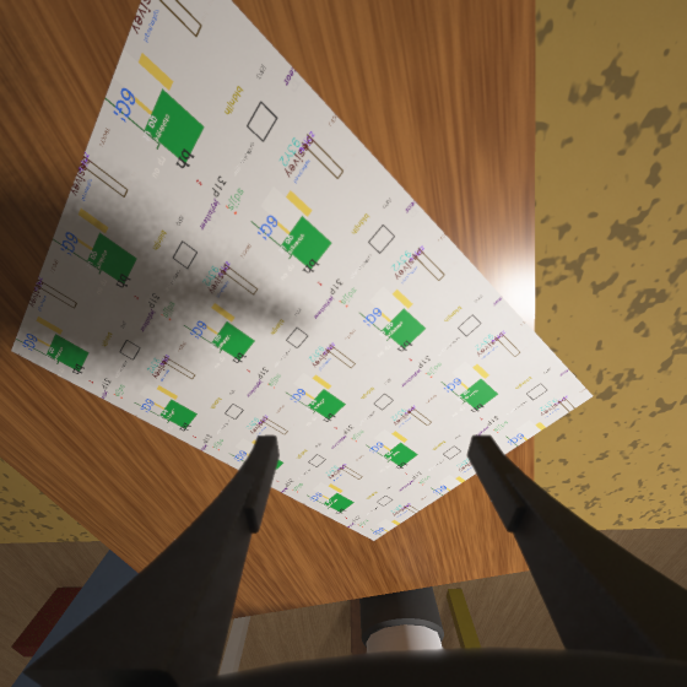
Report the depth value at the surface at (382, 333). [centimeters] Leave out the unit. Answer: 15
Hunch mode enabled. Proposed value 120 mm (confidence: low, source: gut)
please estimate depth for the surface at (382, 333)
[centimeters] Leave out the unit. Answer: 15
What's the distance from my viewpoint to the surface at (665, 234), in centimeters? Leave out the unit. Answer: 13
